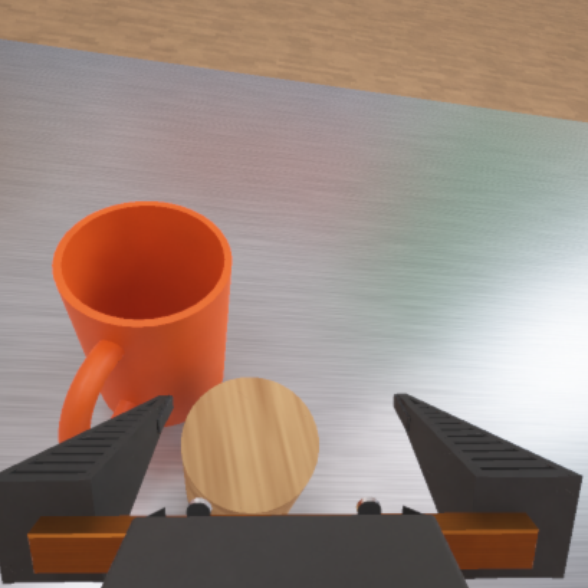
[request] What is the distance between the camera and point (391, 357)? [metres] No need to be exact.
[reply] 0.26m
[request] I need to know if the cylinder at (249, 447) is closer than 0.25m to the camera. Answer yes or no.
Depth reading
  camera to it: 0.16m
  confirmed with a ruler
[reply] Yes
